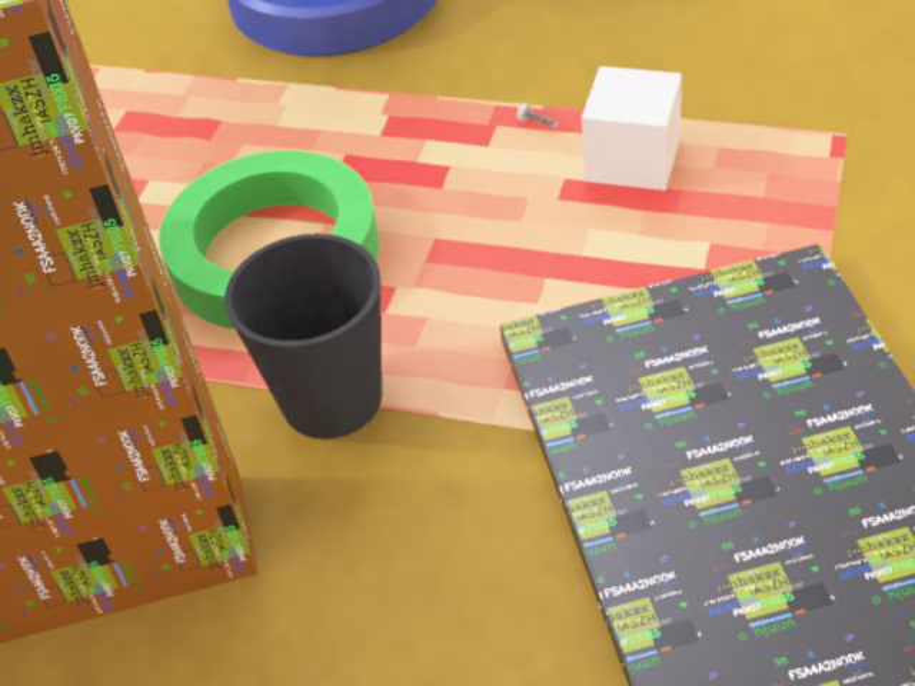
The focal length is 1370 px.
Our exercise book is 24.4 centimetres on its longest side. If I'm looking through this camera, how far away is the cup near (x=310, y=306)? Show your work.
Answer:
Actual span ≈ 9.2 cm
Edges: (303, 235), (303, 435)
Span in the image = 435 − 235 = 200 px
Depth = focal length × actual span / span in the image = 1370 × 9.2 / 200 = 63.0 cm
